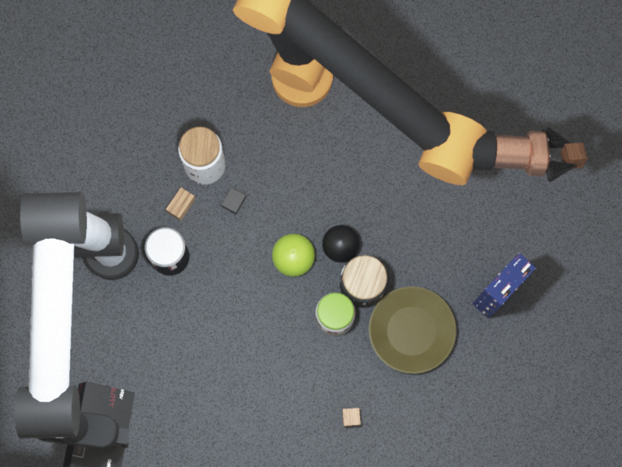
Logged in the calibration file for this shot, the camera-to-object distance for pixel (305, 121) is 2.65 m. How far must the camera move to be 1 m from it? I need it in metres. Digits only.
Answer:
1.65
